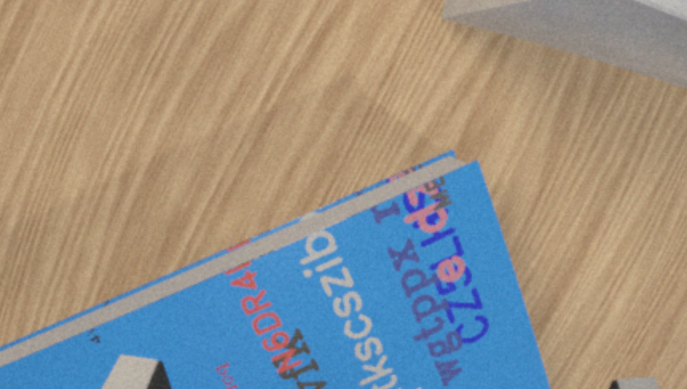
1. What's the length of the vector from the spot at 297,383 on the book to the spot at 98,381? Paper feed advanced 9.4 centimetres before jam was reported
roughly 6.7 centimetres
